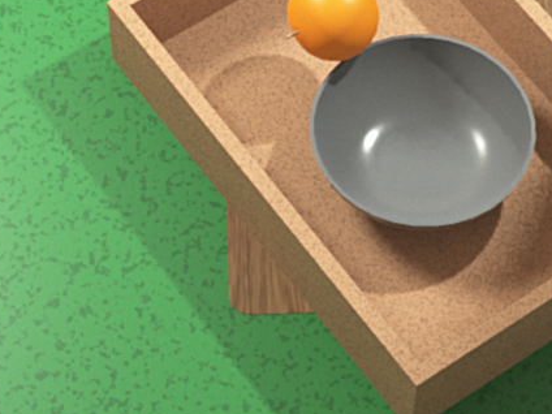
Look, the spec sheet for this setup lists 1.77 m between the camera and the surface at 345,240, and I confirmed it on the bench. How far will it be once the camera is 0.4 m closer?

1.37 m.

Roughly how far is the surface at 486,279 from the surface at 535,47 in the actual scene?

Roughly 0.18 m.

